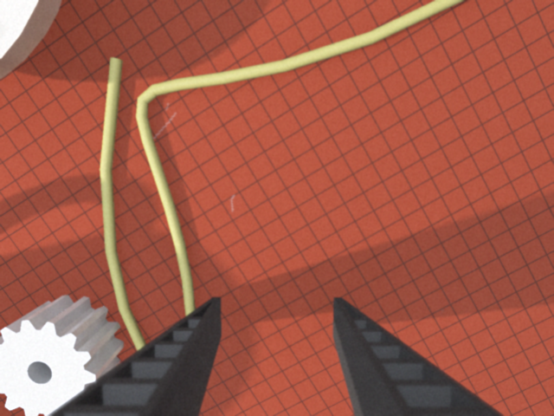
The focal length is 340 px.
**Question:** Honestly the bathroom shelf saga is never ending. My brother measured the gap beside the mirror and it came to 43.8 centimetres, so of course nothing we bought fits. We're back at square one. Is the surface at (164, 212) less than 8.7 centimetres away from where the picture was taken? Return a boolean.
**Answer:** False

